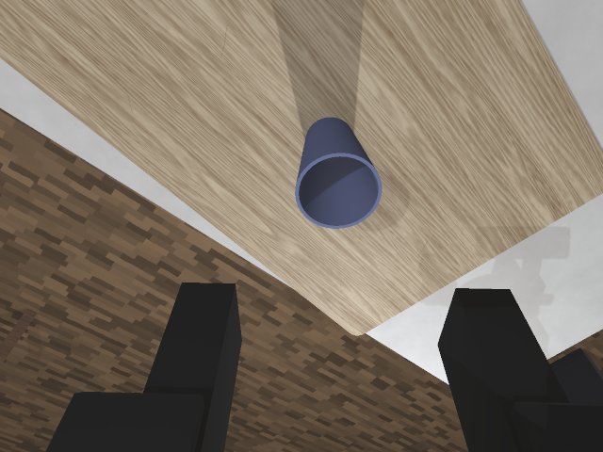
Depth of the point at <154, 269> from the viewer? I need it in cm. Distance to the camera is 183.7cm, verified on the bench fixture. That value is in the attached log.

183.7cm

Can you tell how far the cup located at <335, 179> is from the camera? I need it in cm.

About 49.7cm

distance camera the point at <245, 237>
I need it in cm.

About 60cm

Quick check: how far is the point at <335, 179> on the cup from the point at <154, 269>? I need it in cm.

About 152.5cm

